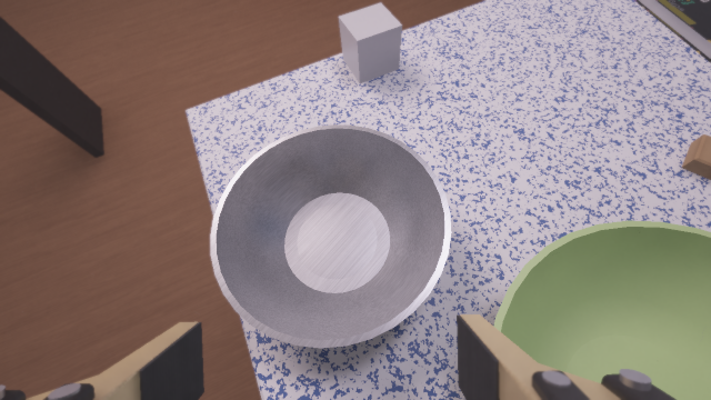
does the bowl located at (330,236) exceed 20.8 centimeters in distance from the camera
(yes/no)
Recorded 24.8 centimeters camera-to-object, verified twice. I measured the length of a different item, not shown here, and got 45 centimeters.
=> yes
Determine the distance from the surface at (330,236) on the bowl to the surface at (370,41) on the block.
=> approx. 20.3 centimeters
